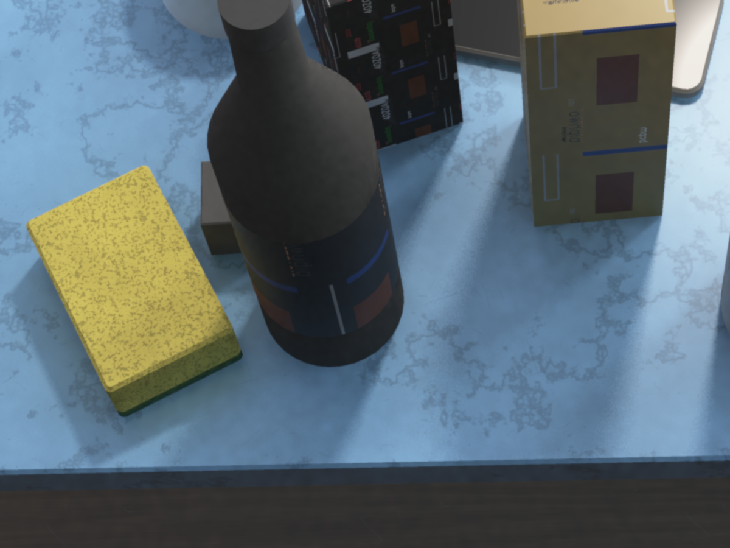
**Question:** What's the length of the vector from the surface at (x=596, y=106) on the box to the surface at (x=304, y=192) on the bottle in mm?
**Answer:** 167

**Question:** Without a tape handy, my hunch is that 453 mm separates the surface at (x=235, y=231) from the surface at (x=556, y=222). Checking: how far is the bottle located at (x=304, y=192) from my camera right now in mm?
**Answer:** 936

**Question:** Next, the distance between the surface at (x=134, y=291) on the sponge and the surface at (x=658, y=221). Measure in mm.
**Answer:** 282

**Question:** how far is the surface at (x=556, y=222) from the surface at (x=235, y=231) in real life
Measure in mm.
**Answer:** 205

